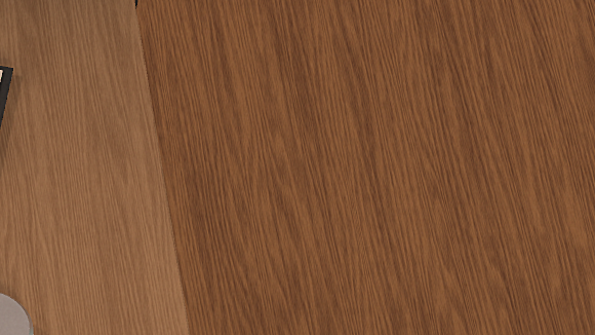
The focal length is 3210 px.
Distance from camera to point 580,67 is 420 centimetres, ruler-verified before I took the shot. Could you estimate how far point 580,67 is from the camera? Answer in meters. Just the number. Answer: 4.2
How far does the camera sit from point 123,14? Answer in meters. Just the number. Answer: 3.18
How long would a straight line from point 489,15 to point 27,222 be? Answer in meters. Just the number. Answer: 1.35
